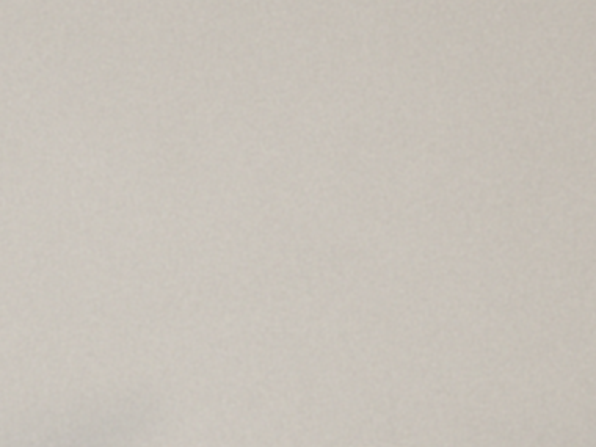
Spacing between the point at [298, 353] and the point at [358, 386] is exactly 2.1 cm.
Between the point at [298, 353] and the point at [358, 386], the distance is 2.1 cm.
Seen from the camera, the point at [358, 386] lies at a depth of 24.5 cm.
